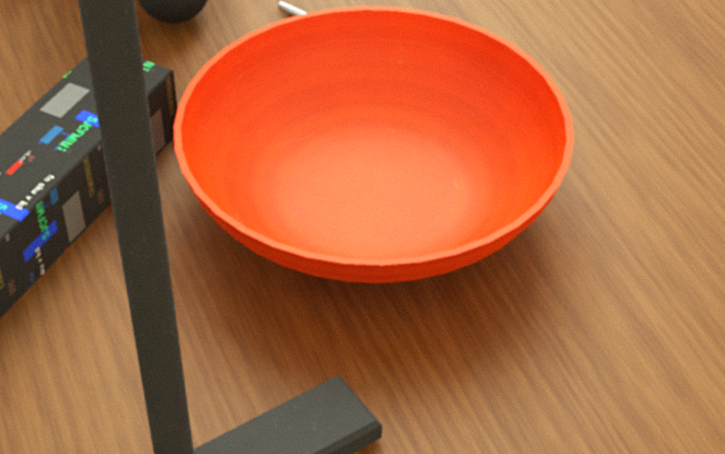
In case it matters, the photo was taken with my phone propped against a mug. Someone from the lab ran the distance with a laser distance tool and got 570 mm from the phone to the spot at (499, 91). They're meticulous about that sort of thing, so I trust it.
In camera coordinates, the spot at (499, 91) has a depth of 570 mm.
